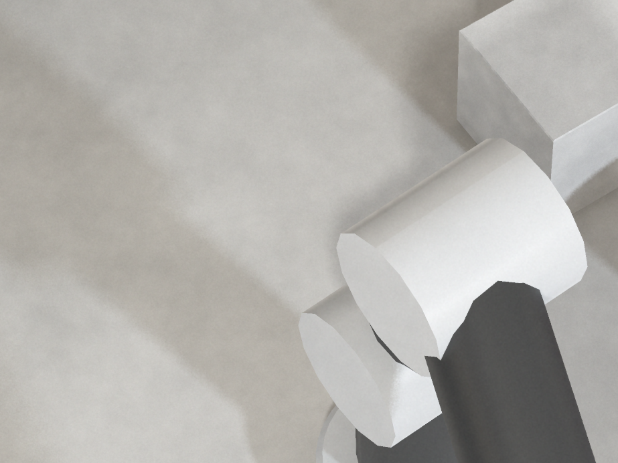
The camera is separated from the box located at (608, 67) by 2.13 m.
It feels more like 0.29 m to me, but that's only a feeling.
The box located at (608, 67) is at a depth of 2.13 m.
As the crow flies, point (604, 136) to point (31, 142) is 0.37 m.
